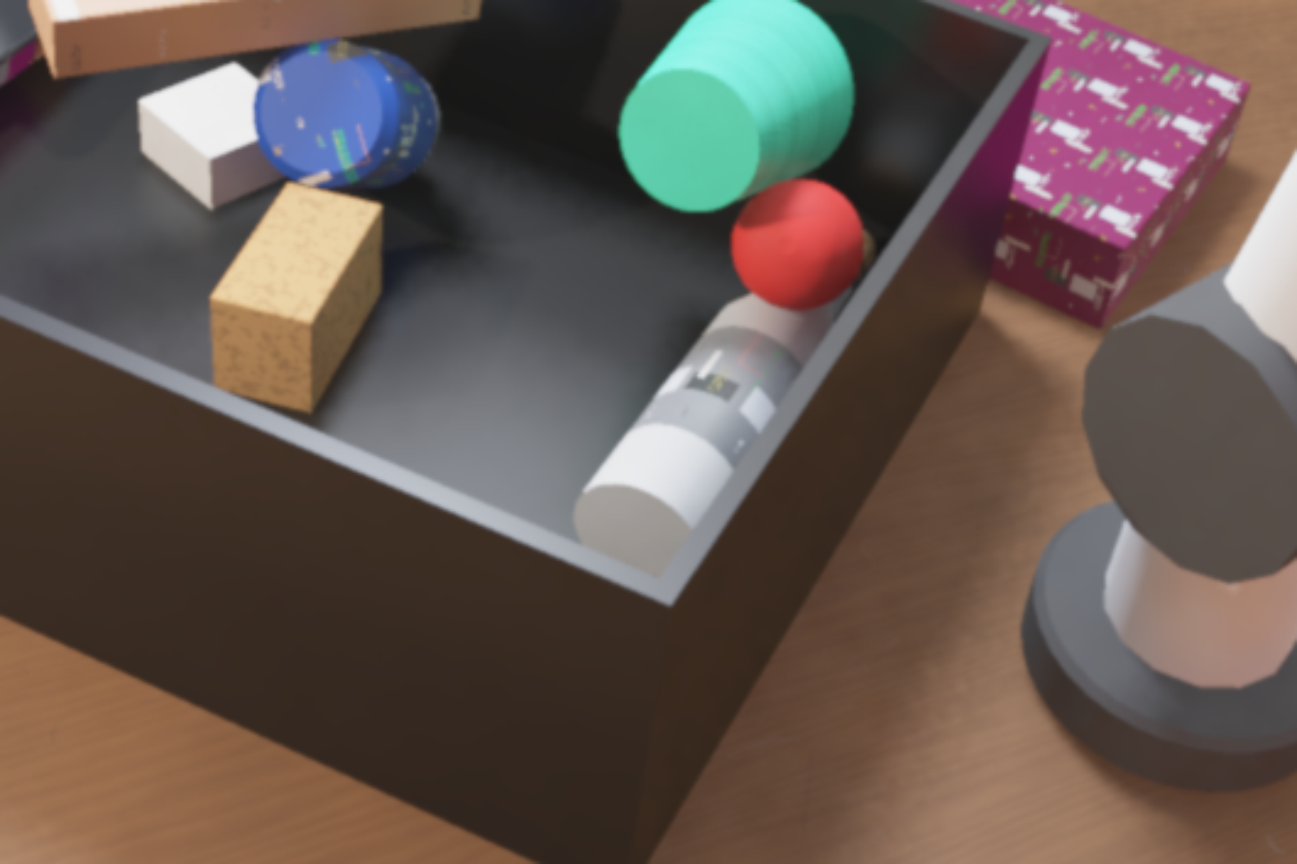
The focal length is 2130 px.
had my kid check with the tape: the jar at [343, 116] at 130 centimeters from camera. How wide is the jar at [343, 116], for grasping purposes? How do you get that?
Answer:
Depth = 130.0 cm, as given
Edges: (253, 113), (436, 113)
Size in pixels = 436 - 253 = 183 px
True size = depth * size in pixels / focal length = 130.0 * 183 / 2130 = 11.2 cm
